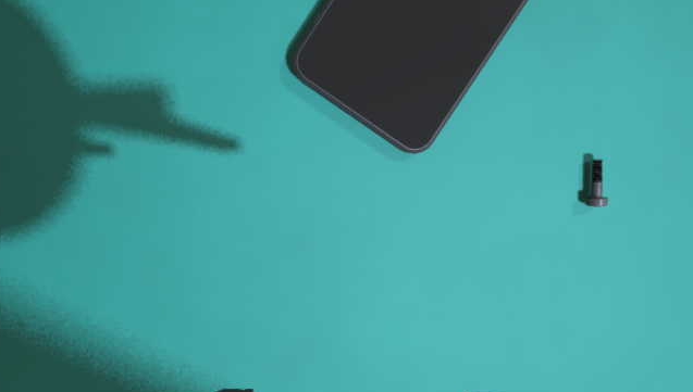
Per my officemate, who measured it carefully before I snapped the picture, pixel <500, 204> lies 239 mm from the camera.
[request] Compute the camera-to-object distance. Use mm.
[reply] 239 mm
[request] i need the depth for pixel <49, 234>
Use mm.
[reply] around 220 mm
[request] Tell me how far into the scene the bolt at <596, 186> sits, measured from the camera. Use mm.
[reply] around 236 mm
